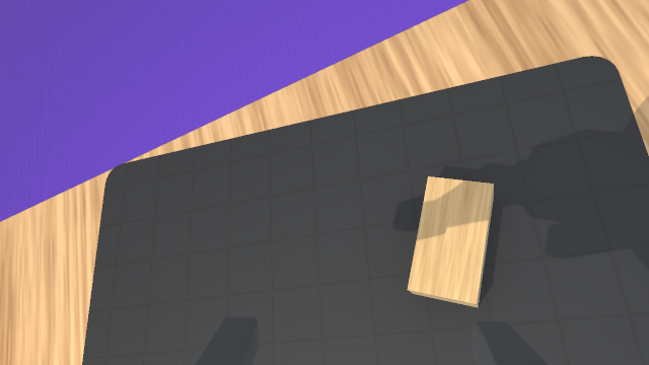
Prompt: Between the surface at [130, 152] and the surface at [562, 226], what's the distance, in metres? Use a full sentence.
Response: Between the surface at [130, 152] and the surface at [562, 226], the distance is 1.132 meters.

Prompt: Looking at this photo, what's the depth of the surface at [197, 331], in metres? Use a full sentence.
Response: The surface at [197, 331] has a depth from the camera of 0.251 meters.

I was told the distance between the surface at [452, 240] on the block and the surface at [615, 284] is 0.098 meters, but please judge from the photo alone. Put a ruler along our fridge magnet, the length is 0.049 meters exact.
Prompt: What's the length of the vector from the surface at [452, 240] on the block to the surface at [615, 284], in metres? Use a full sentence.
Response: The vector from the surface at [452, 240] on the block to the surface at [615, 284] has a length of 0.069 meters.

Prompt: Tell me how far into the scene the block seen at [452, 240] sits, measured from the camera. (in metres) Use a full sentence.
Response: Seen from the camera, the block seen at [452, 240] lies at a depth of 0.204 meters.

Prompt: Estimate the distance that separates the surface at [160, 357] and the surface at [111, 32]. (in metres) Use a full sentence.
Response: The Euclidean distance from the surface at [160, 357] to the surface at [111, 32] measures 1.339 meters.

